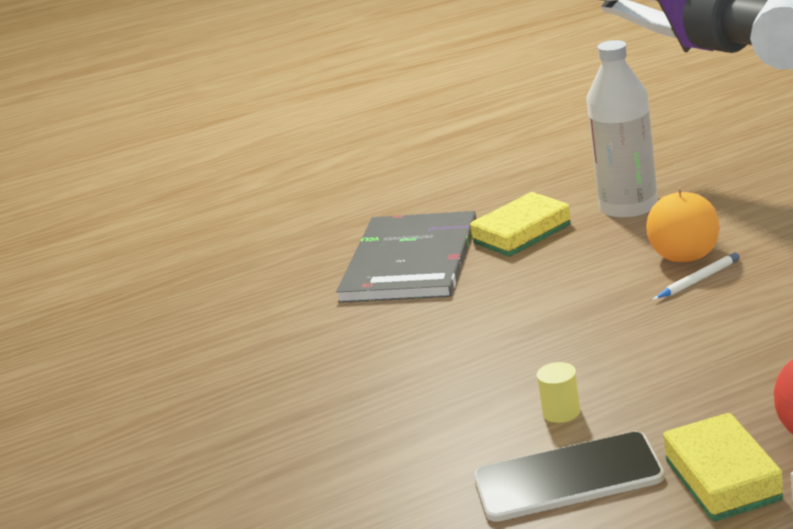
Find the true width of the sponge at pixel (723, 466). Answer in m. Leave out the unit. 0.066
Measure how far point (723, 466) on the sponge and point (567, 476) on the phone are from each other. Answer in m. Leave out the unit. 0.129
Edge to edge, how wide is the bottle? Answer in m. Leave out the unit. 0.066
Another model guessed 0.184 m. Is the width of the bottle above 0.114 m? no
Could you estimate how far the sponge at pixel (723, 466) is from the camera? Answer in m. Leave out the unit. 1.139
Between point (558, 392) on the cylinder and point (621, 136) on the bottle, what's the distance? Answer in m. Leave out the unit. 0.405
